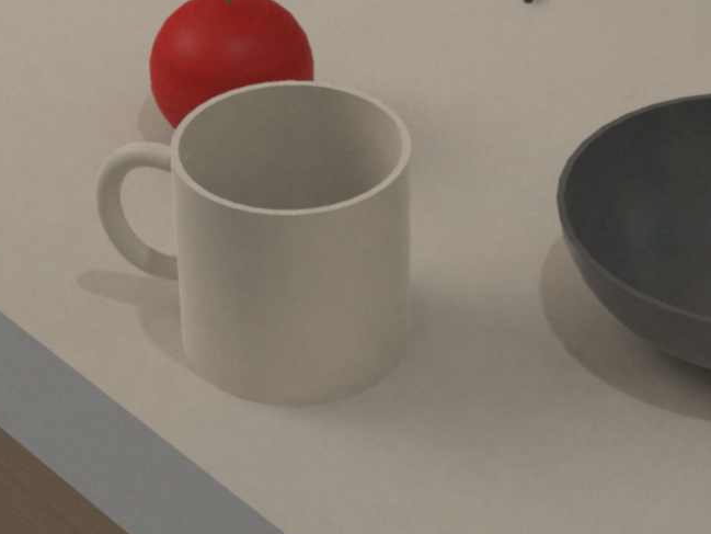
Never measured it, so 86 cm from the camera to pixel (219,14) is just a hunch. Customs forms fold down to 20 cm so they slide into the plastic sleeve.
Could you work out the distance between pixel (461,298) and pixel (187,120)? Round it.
14 cm.
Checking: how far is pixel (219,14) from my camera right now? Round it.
106 cm.
